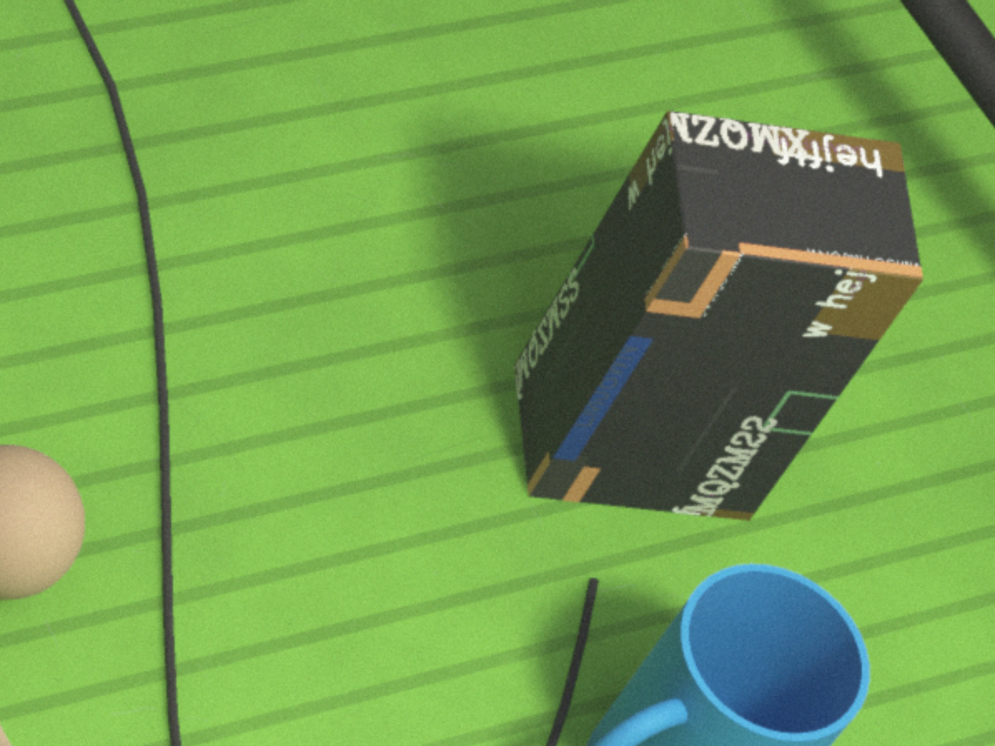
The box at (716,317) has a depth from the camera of 5.1 ft.
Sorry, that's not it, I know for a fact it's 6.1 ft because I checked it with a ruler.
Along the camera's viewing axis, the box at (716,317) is 6.1 ft out.
